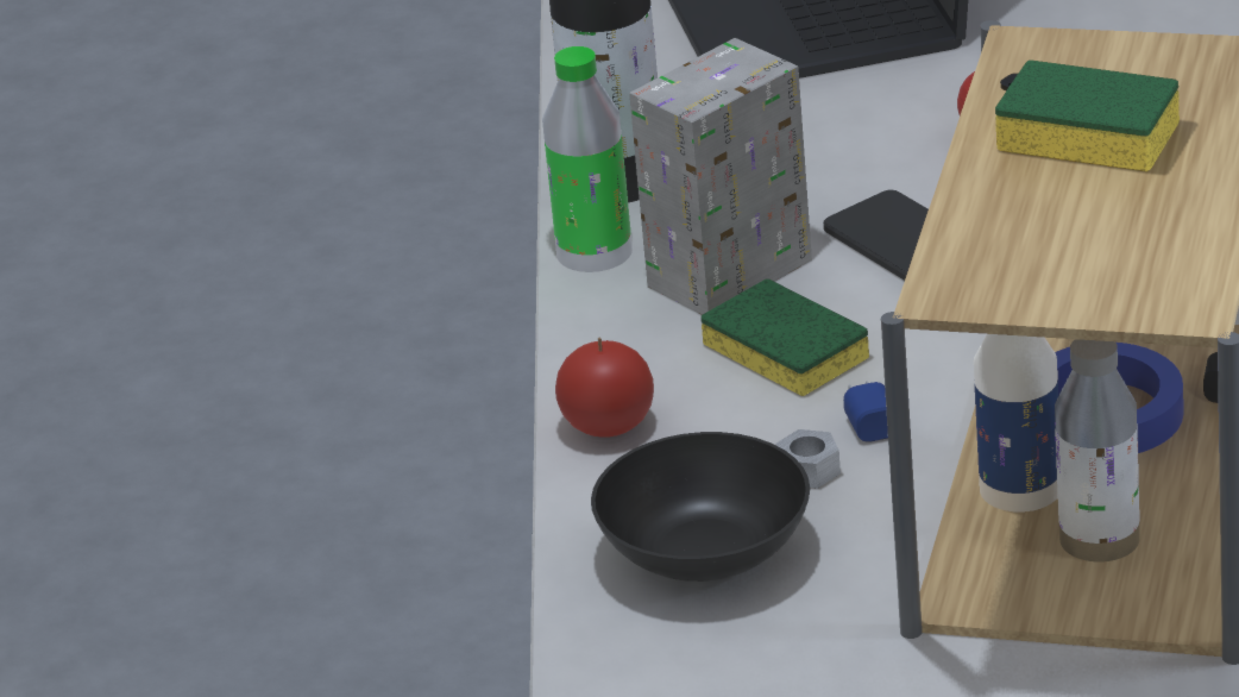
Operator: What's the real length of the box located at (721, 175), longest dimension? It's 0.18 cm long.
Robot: 0.18 cm can't be right. It looks like about 0.18 m.
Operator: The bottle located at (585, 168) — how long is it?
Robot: Approximately 0.17 m.
